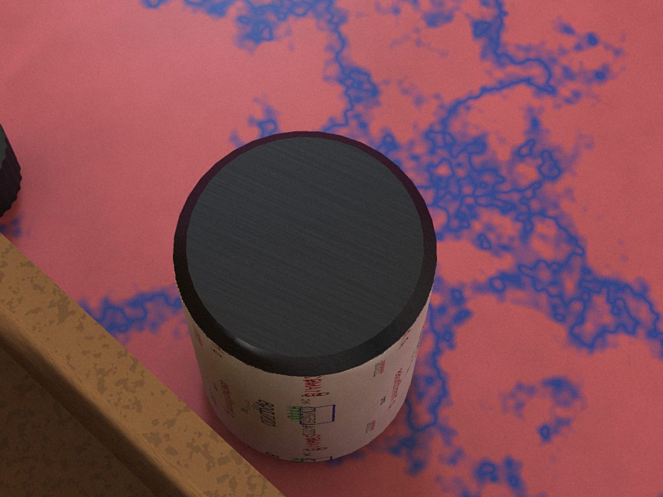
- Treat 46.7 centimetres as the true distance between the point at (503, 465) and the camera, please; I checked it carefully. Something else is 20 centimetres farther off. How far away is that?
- 66.7 centimetres
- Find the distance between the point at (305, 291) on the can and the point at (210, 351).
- 3.5 centimetres
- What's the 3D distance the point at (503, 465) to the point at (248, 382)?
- 12.1 centimetres
